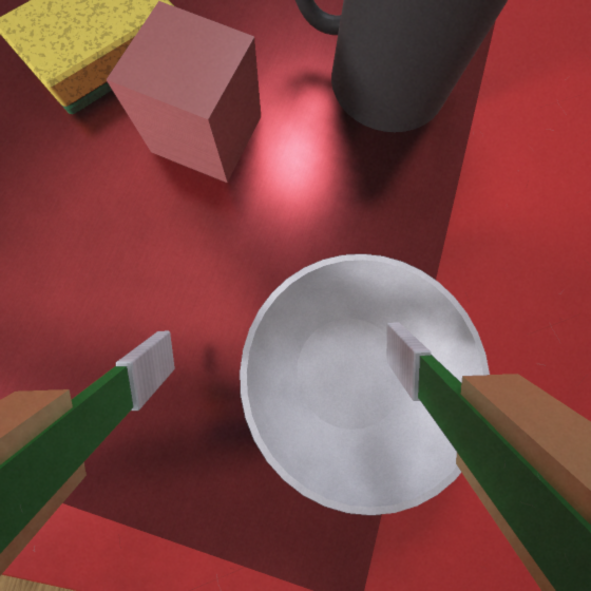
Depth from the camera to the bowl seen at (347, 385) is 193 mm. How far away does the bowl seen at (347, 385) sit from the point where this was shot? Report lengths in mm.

193 mm

